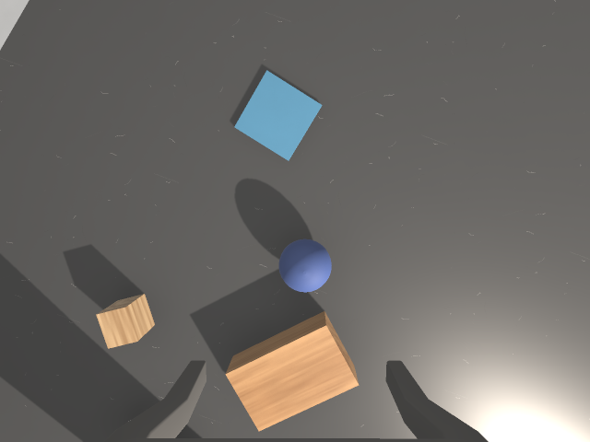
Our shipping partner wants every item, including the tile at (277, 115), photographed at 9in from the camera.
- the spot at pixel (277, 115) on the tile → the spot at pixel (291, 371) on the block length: 8.3in
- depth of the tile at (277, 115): 11.2in
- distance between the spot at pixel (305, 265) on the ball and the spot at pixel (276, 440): 7.4in
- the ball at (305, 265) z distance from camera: 10.3in
